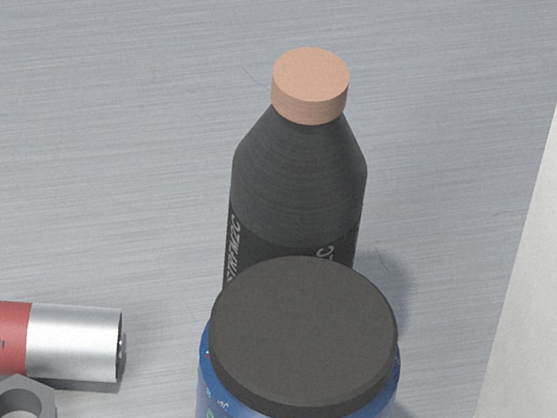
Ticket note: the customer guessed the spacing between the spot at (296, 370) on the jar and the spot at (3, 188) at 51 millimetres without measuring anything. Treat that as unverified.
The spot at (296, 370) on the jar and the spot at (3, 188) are 251 millimetres apart.
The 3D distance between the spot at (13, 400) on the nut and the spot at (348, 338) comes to 173 millimetres.
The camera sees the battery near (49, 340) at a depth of 802 millimetres.
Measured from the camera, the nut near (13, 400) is 806 millimetres away.
